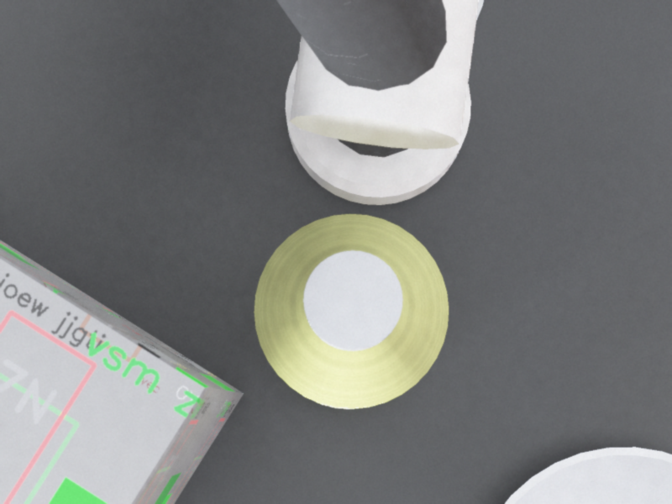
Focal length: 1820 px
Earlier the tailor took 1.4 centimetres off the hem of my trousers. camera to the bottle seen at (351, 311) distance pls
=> 55.3 centimetres
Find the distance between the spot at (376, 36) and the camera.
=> 50.3 centimetres
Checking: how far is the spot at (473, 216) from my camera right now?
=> 75.1 centimetres
